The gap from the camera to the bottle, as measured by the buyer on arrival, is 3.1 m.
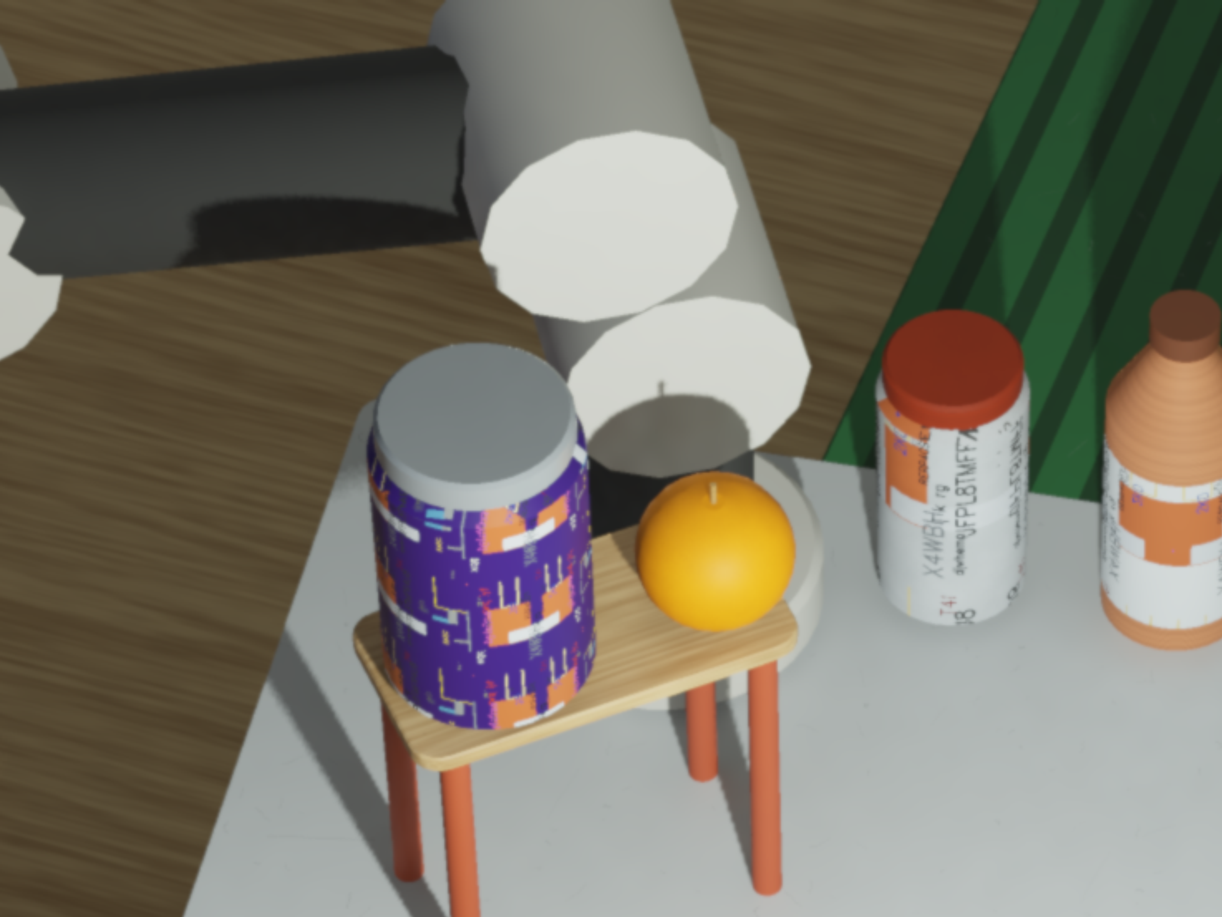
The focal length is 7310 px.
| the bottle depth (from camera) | 3.1 m. |
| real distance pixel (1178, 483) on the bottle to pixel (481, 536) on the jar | 0.4 m. |
